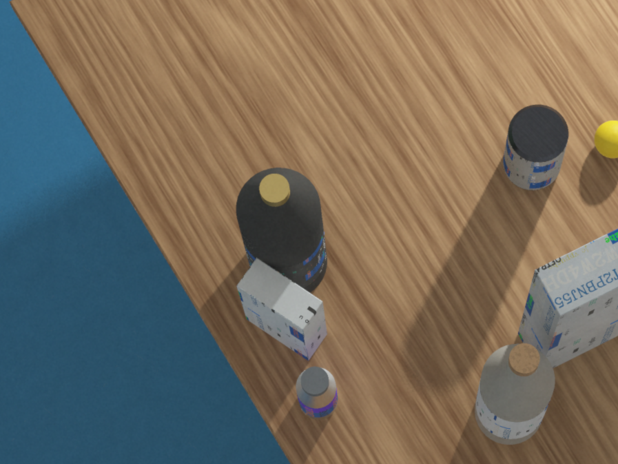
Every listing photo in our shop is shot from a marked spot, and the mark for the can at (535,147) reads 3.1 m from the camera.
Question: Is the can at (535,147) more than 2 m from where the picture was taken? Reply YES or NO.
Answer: YES.

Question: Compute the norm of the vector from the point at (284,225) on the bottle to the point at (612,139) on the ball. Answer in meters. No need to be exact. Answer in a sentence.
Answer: I get 0.6 m.

